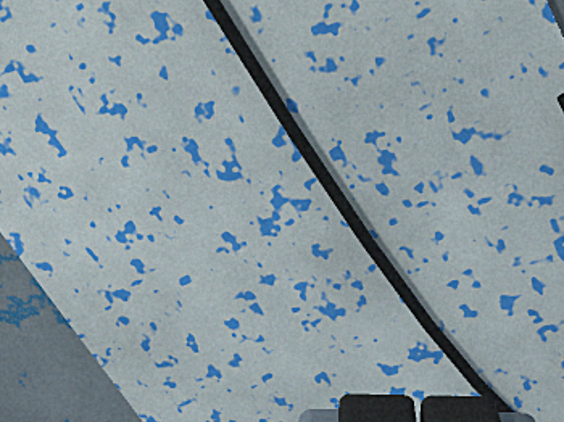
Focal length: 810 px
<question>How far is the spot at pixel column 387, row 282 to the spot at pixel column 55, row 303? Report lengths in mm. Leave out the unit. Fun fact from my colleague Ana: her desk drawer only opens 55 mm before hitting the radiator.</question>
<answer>127</answer>
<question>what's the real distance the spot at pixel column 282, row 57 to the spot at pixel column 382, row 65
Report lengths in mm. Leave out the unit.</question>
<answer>30</answer>
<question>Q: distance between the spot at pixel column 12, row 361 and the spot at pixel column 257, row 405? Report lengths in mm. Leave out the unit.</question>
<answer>102</answer>
